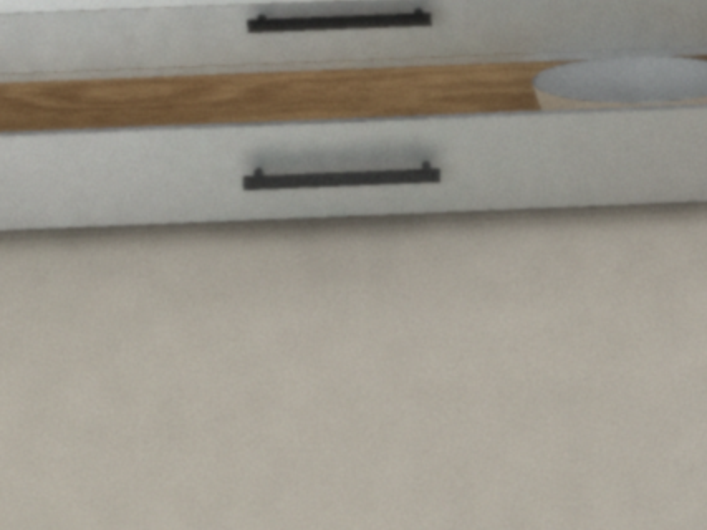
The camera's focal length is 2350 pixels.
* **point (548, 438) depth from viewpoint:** 1.38 m
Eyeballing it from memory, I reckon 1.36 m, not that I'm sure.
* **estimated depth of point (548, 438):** 1.38 m
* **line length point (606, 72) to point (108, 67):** 0.42 m
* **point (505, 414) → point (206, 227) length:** 0.49 m
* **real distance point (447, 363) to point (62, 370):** 0.25 m
